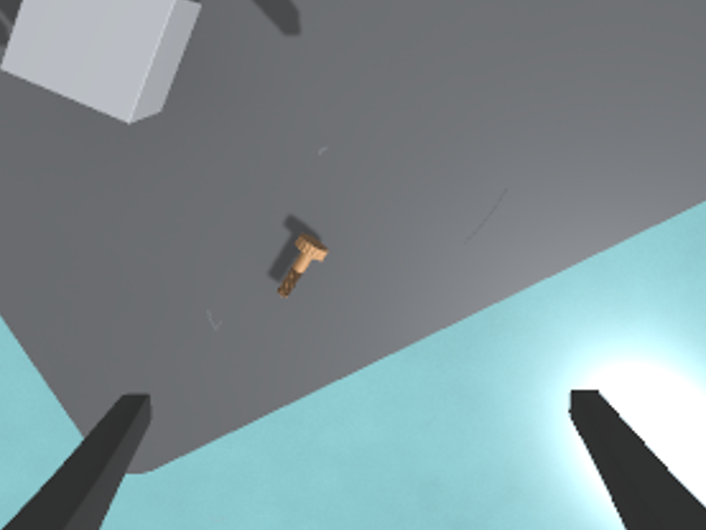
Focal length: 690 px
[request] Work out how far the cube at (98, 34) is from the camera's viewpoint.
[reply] 160 mm
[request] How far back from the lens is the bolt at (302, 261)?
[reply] 205 mm
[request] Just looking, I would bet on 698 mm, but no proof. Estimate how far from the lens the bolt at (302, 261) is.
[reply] 205 mm
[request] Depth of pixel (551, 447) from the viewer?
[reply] 238 mm
